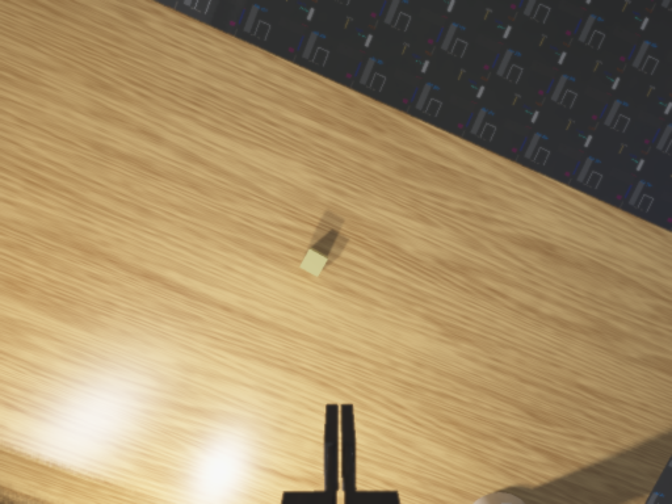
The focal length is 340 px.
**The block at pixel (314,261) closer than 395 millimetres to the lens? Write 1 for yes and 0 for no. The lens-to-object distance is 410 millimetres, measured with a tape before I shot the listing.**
0

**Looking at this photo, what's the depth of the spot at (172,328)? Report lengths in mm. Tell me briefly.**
441 millimetres from the camera.

